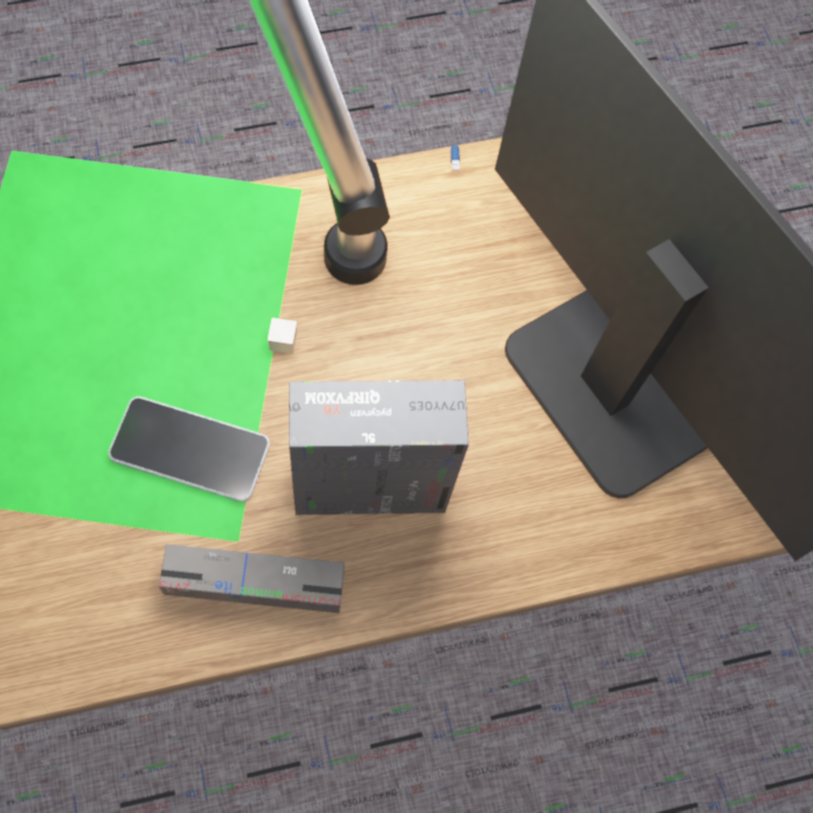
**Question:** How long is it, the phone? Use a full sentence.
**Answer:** Along its longest axis, the phone measures 157 mm.

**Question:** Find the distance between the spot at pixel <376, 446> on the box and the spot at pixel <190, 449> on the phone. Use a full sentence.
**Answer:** Going straight from the spot at pixel <376, 446> on the box to the spot at pixel <190, 449> on the phone covers 281 mm.

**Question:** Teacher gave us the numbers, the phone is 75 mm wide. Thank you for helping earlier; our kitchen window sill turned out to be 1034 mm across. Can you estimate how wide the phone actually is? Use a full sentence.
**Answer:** Edge to edge, the phone spans 75 mm.

